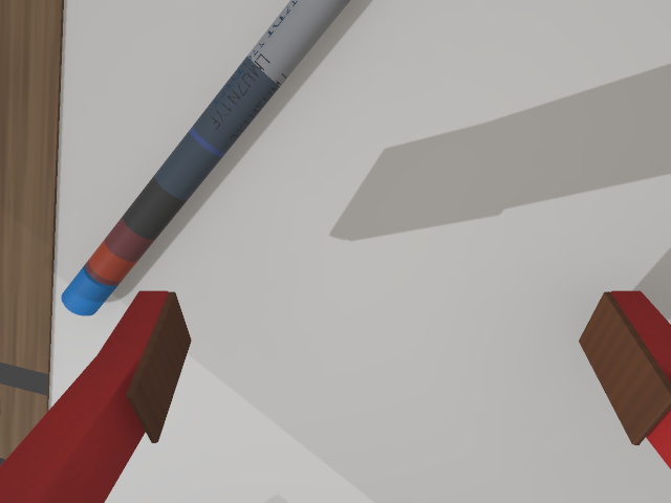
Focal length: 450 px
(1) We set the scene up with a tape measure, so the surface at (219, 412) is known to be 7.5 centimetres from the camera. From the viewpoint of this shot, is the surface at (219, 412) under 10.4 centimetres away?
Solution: Yes.
